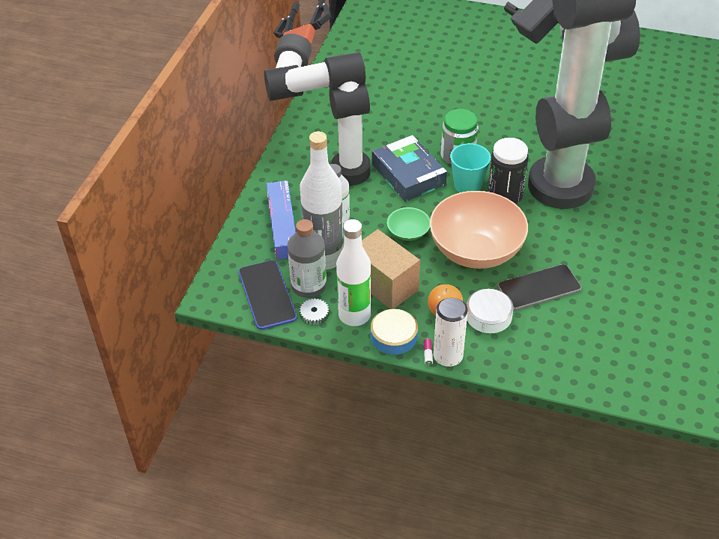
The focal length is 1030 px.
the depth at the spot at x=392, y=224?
The spot at x=392, y=224 sits about 2.05 metres away.

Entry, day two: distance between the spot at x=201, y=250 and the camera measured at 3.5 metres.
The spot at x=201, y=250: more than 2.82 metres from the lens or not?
Yes.

